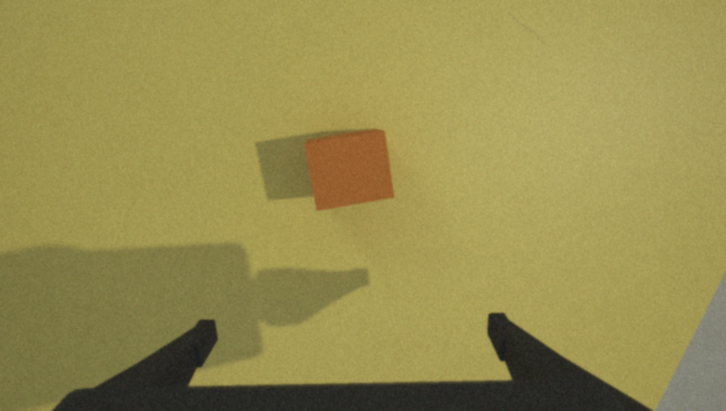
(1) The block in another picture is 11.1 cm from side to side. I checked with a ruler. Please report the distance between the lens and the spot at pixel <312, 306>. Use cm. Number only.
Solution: 21
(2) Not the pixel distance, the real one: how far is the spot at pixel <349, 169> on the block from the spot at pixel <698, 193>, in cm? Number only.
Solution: 18.7
